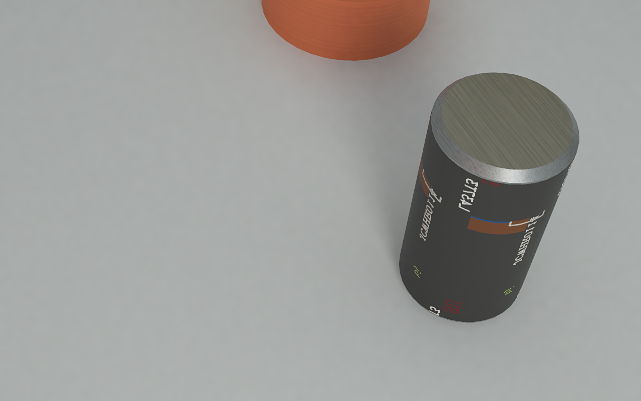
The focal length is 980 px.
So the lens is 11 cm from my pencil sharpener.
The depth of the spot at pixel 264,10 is 64 cm.
